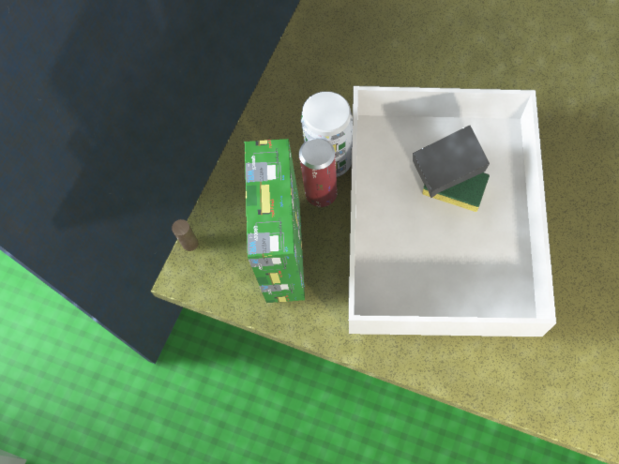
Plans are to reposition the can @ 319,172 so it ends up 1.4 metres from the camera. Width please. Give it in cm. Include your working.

Distance from the camera ≈ 98.4 cm
Endpoints: (302, 174), (335, 170)
Size in pixels = √((335 - 302)² + (174 - 170)²) = 33 px
Focal length ≈ 660 px
Actual size = distance from the camera · size in pixels / focal length = 98.4 · 33 / 660 = 4.9 cm
